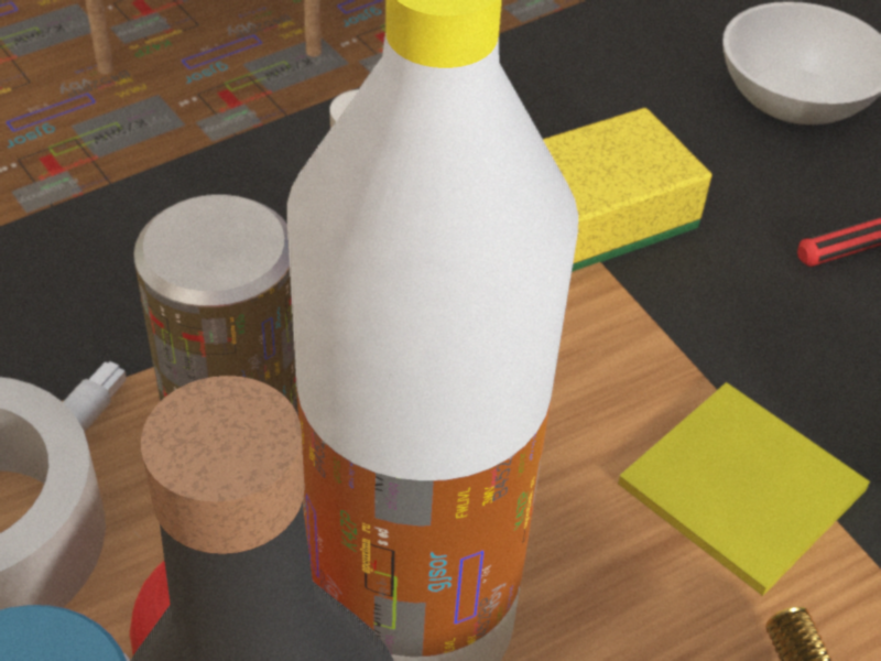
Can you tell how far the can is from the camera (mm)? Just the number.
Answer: 521
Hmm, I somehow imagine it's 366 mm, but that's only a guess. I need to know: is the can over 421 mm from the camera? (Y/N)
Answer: Y
